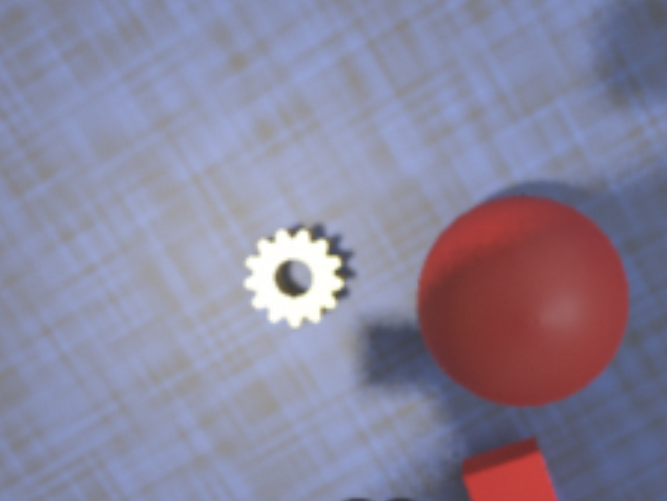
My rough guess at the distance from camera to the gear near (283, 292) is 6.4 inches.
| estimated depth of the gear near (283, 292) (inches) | 8 |
